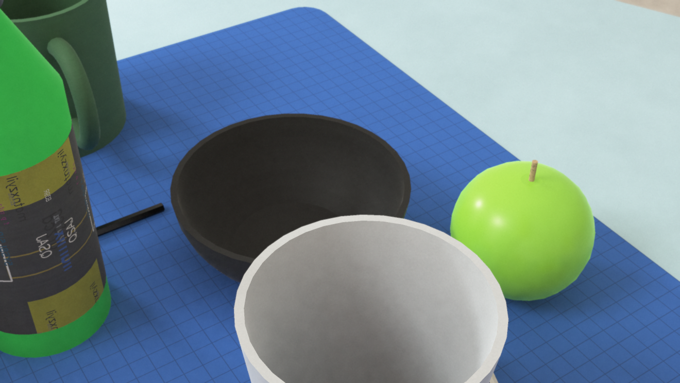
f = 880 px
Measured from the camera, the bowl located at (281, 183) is 45.1 cm away.
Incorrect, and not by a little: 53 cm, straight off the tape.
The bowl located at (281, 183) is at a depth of 53 cm.
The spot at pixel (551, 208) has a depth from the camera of 43.5 cm.
